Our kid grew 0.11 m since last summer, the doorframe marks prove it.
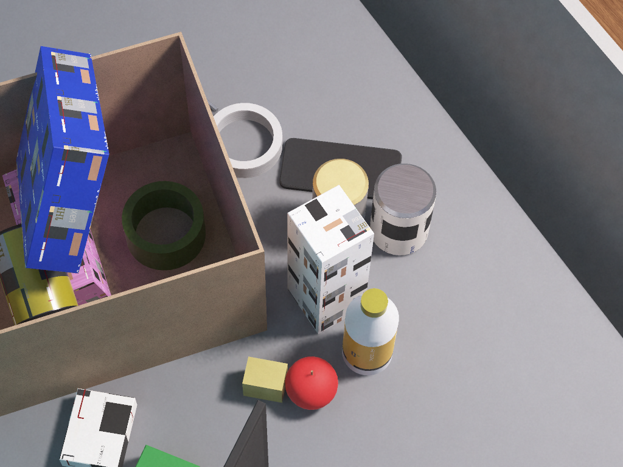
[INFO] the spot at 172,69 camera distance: 1.62 m
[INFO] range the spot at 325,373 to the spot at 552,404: 0.28 m
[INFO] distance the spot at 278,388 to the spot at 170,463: 0.15 m
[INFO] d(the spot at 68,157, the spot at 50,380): 0.3 m
